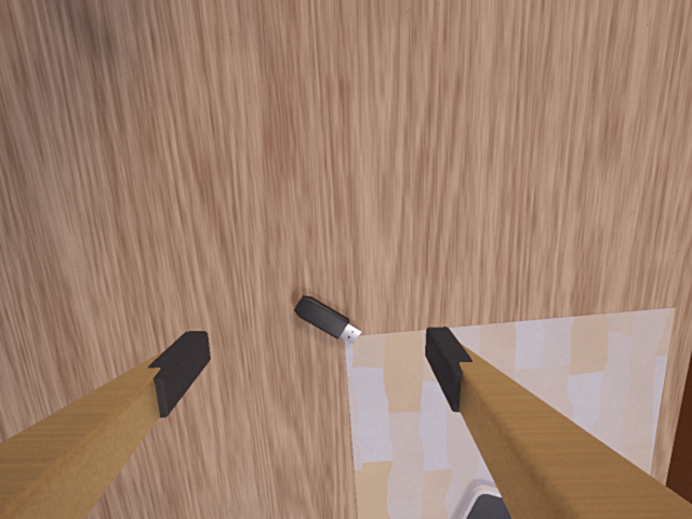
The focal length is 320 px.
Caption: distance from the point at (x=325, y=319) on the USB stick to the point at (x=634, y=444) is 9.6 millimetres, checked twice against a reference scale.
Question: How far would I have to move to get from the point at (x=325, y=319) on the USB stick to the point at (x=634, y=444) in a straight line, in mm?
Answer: That 9.6 millimetres doesn't fit this picture. I'd estimate 302 millimetres.

